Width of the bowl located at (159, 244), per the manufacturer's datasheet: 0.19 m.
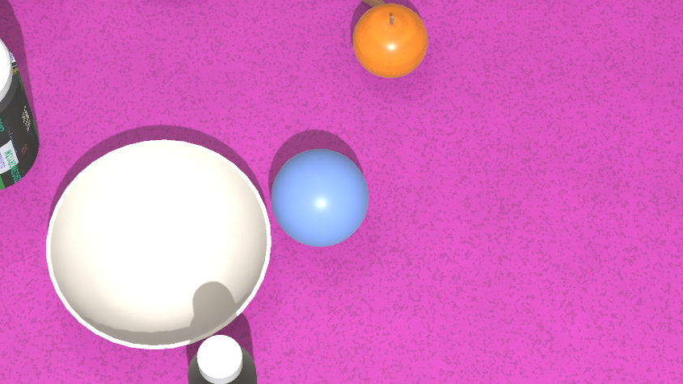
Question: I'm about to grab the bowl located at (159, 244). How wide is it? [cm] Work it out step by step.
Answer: Physical size ≈ 19.0 cm (from the question)
No estimate is needed, so the answer is 19.0 cm.
